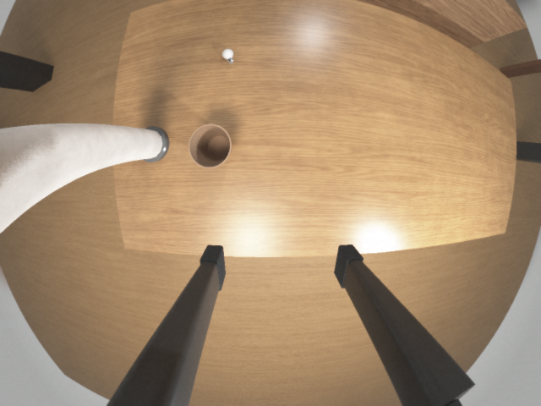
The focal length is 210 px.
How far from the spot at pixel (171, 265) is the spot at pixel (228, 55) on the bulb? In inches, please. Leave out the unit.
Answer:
48.2
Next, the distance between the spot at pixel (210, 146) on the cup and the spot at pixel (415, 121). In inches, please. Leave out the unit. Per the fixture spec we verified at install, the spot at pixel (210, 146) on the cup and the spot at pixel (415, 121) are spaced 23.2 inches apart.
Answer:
23.2
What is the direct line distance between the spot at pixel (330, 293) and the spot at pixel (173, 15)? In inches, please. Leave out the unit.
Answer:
67.2
